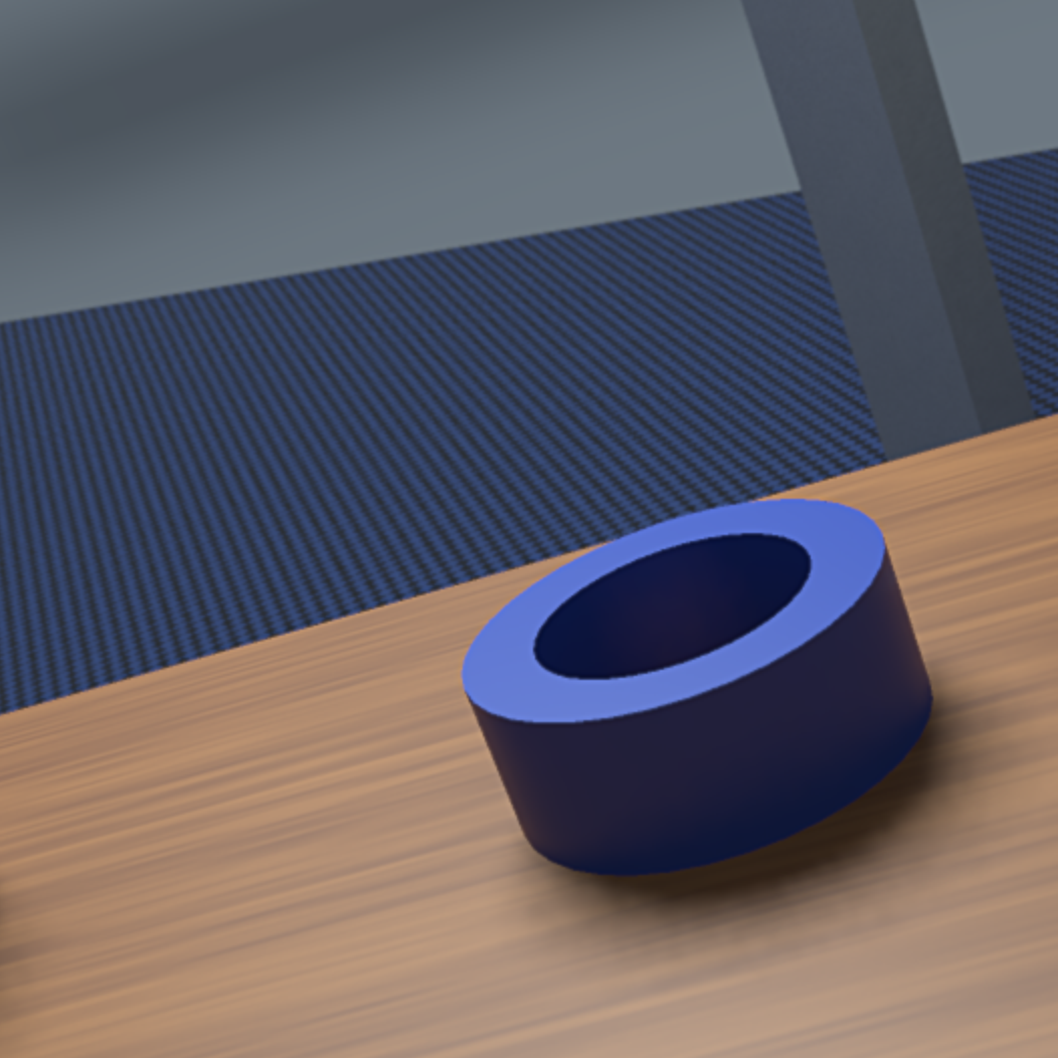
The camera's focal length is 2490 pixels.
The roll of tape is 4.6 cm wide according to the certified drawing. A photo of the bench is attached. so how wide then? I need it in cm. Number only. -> 4.6
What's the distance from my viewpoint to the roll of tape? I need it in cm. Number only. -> 25.1
